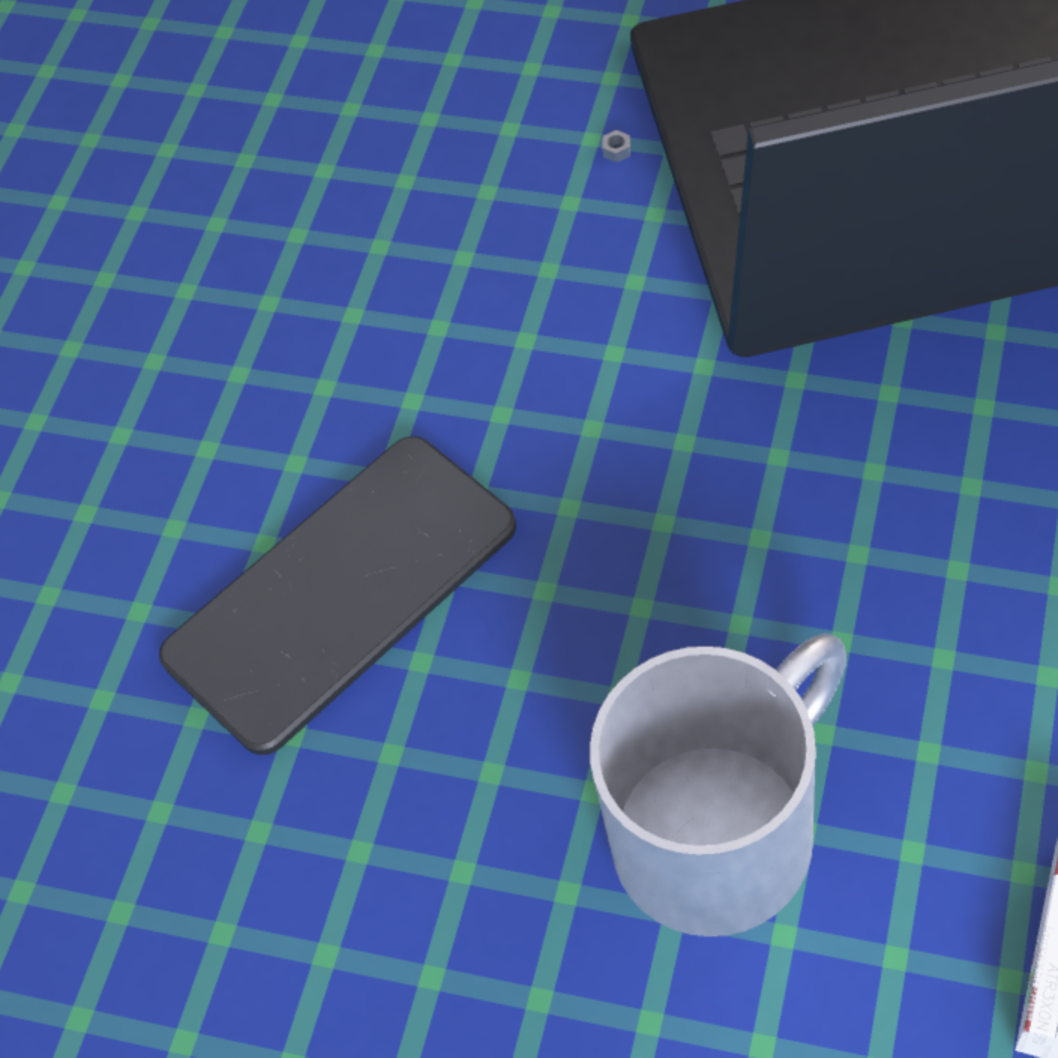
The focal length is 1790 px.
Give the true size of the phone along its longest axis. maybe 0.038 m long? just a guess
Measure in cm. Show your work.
Distance from the camera ≈ 73.4 cm
Edges: (205, 709), (465, 473)
Size in the image = √((465 − 205)² + (709 − 473)²) = 351 px
Actual size = distance from the camera × size in the image ÷ focal length = 73.4 × 351 ÷ 1790 = 14.4 cm
